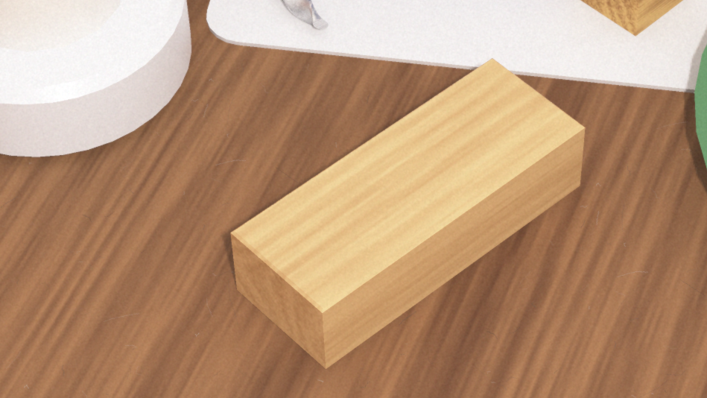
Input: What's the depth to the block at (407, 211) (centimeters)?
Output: 69.3 cm.
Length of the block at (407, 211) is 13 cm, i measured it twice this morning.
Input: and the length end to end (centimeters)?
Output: 13 cm.
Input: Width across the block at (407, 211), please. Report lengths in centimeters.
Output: 5.7 cm.
